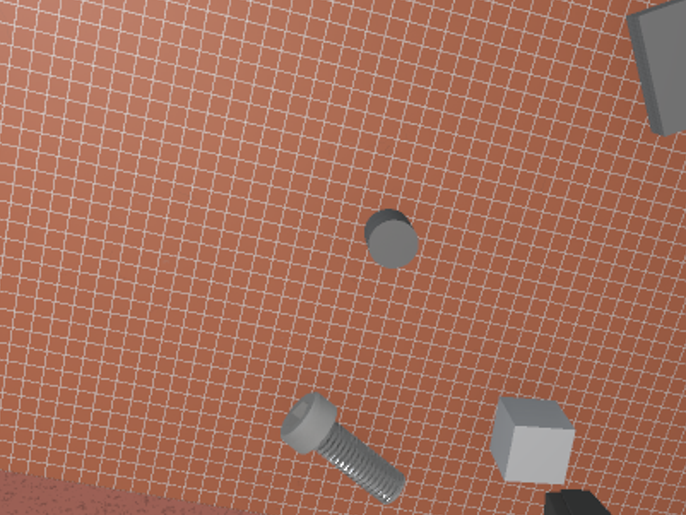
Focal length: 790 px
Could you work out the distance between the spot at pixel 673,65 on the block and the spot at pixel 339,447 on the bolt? About 25.5cm apart.
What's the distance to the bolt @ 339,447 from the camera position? About 42cm.
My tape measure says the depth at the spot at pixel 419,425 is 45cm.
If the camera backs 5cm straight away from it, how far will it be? Going by the figure you gave, it's 50cm.
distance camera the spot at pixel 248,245 The camera is 41.2cm from the spot at pixel 248,245.
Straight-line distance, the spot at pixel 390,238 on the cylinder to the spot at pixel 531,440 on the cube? Straight line: 13.3cm.
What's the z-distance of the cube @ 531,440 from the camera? The camera is 41.9cm from the cube @ 531,440.
